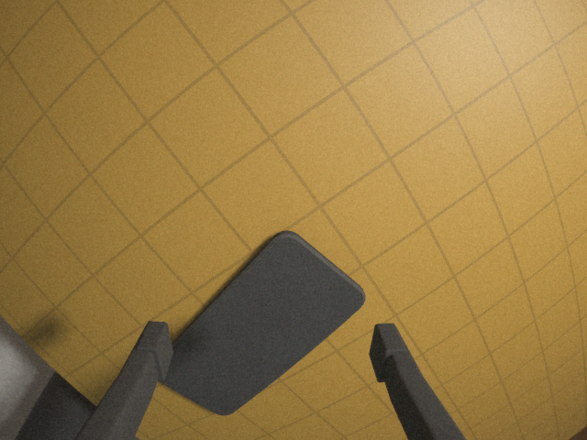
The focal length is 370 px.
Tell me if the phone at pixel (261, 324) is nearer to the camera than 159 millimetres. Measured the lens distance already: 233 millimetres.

nope

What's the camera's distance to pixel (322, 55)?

about 186 millimetres

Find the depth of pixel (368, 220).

about 222 millimetres

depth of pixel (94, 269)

about 220 millimetres

